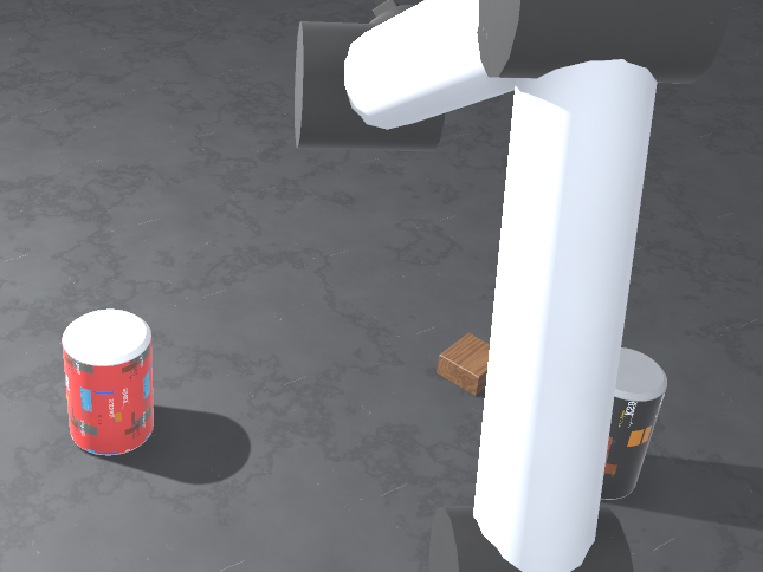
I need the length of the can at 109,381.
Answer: Roughly 12.5 cm.
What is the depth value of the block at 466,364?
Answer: Its depth is about 101.6 cm.
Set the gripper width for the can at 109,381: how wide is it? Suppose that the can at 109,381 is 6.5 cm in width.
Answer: 6.5 cm
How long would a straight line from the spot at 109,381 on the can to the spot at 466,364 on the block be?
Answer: 32 cm
